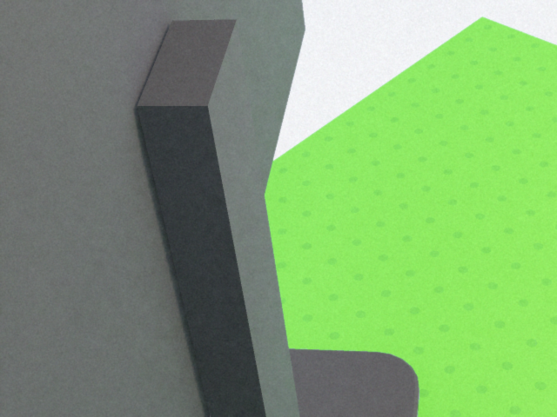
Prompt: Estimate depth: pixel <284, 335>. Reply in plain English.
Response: The scene depth at pixel <284, 335> is 540 millimeters.

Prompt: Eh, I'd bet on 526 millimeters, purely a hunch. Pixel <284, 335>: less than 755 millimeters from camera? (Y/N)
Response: Y.

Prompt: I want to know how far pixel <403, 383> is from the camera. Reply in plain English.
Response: Relative to the camera, pixel <403, 383> sits at a depth of 644 millimeters.

